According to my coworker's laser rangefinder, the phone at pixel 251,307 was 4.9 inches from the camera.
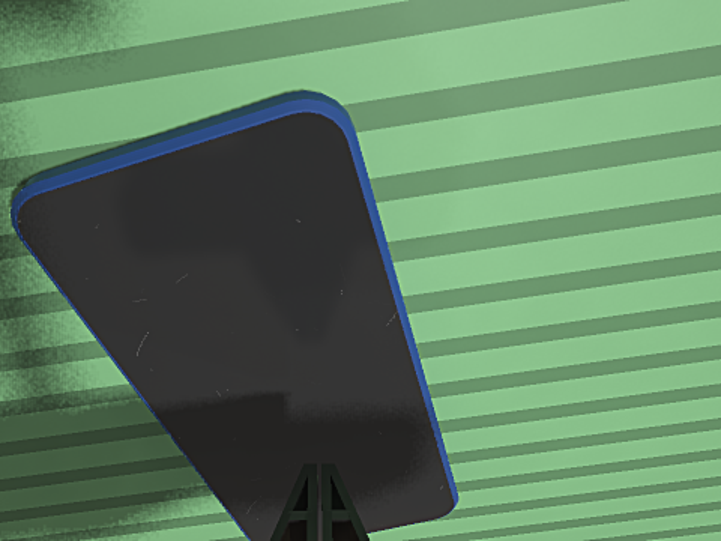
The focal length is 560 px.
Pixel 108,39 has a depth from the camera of 3.7 inches.
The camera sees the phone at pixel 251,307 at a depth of 4.9 inches.
